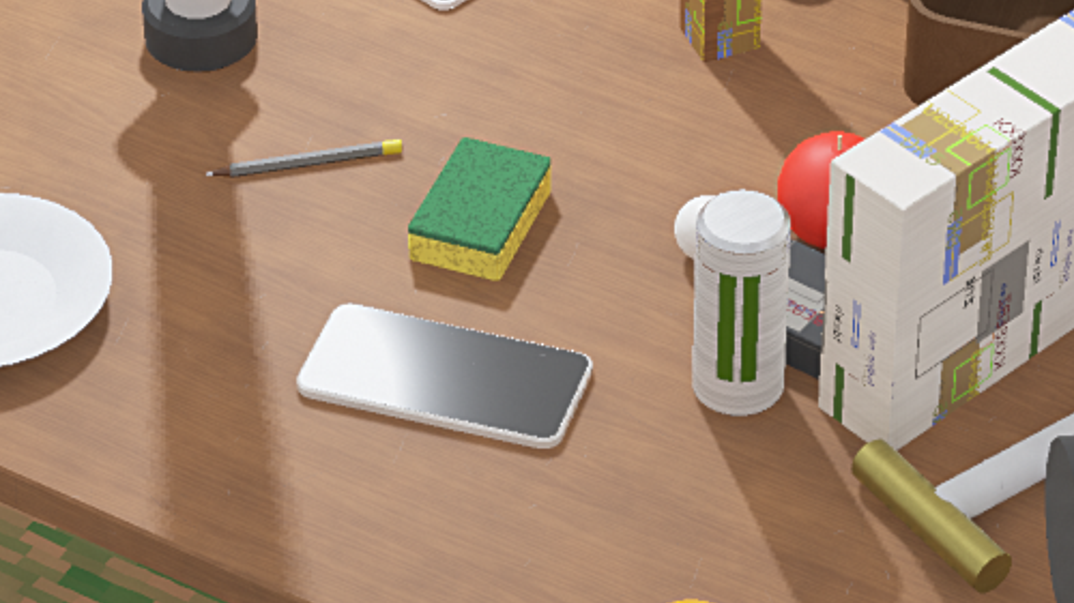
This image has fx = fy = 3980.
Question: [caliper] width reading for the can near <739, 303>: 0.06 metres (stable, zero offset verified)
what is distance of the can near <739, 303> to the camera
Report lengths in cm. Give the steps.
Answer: Actual size = 6.0 cm (given)
Opposite edges: (694, 301), (784, 305)
Size in the image = √((784 − 694)² + (305 − 301)²) = 90 px
Distance from the camera = focal length × actual size / size in the image = 3980 × 6.0 / 90 = 265.3 cm
